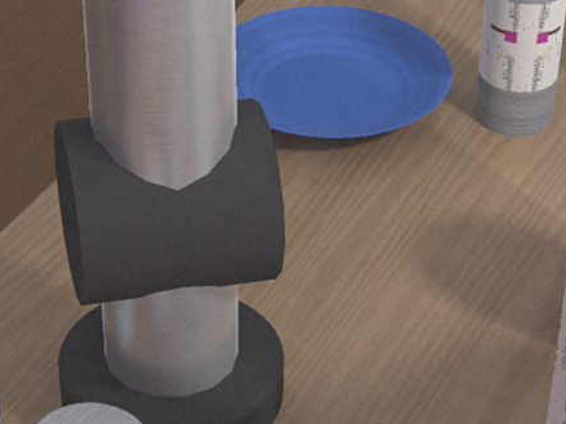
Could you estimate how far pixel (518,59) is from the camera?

1427 mm

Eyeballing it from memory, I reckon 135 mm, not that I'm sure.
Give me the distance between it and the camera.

1427 mm

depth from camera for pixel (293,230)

1368 mm

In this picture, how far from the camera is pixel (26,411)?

1211 mm

